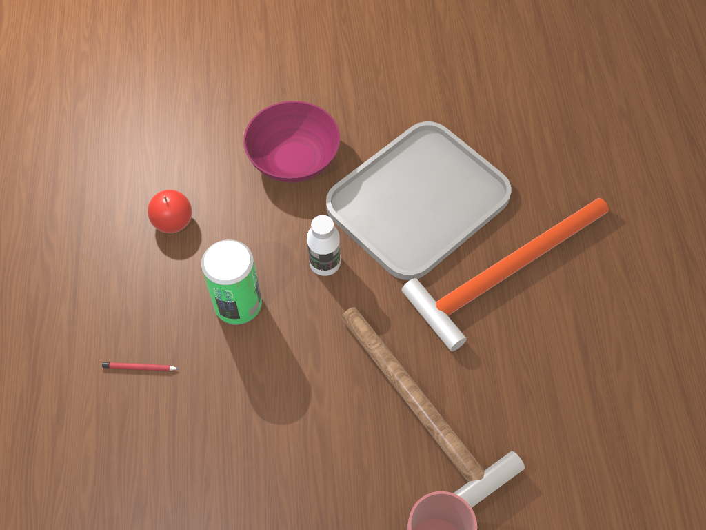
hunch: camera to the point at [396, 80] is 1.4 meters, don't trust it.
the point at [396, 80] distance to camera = 1.46 meters
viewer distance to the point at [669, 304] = 1.26 meters
